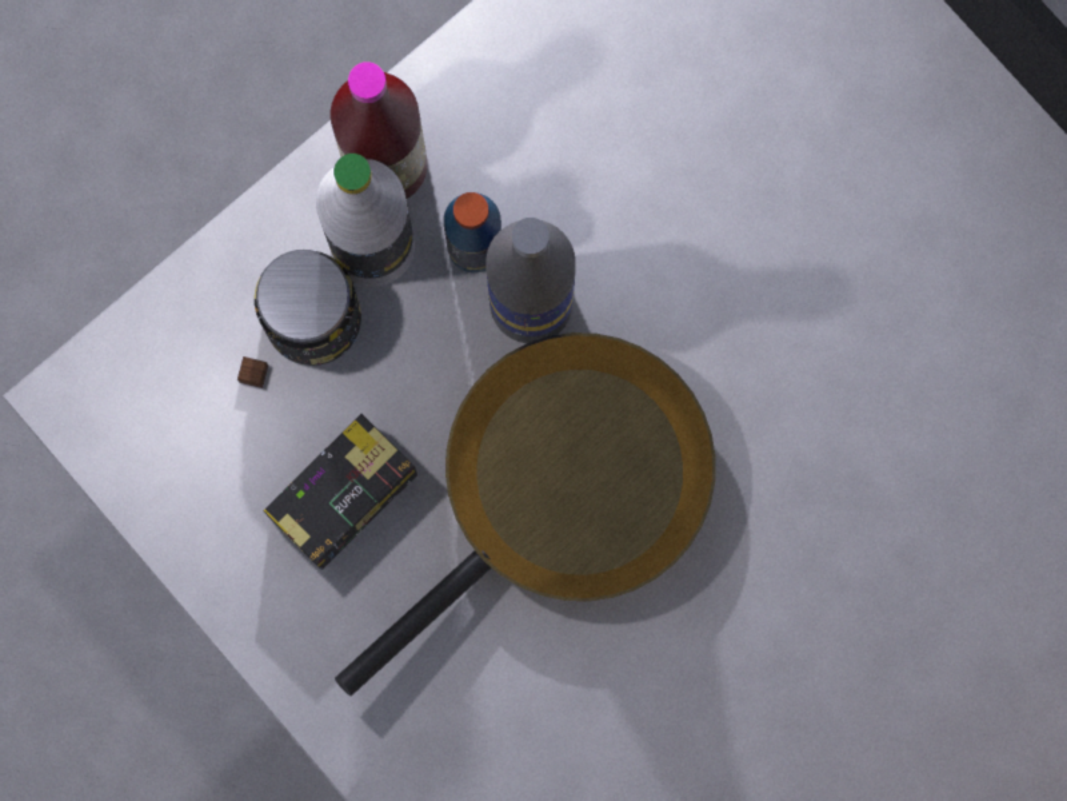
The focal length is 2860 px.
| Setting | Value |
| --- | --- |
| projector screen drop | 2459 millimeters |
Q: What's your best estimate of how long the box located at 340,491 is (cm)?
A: 12
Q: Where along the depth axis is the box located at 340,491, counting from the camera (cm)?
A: 251
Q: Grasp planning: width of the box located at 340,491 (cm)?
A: 7
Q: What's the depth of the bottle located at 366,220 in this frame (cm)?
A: 239
